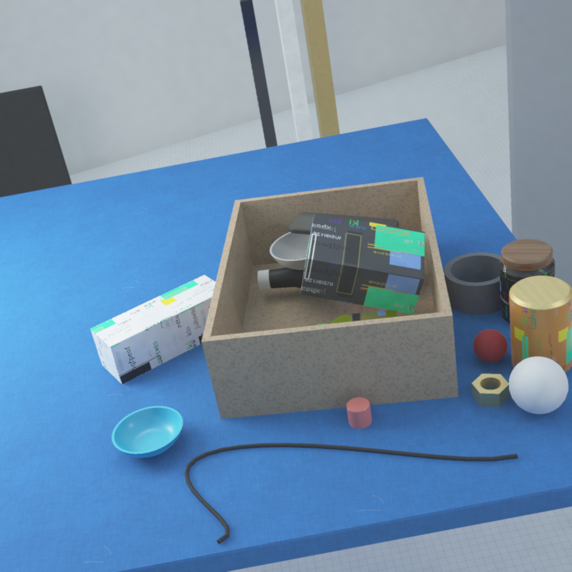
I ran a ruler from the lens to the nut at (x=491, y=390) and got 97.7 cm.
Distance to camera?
97.7 cm
